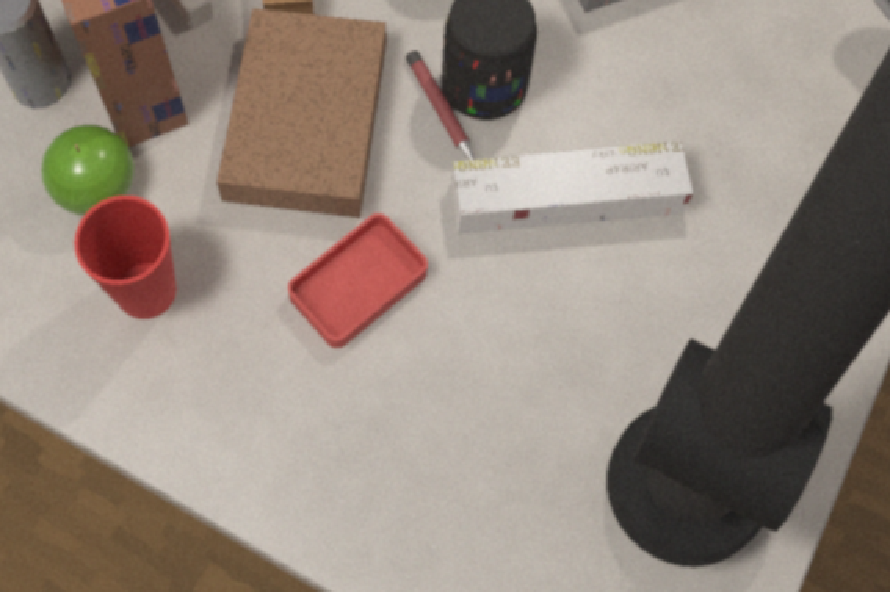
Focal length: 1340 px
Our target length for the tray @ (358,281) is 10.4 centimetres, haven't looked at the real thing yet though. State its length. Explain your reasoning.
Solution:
Distance from the camera: about 106.5 cm
Endpoints: (308, 320), (407, 239)
Size in the image = sqrt((407 - 308)^2 + (320 - 239)^2) = 128 px
Actual size = distance from the camera * size in the image / focal length = 106.5 * 128 / 1340 = 10.2 cm
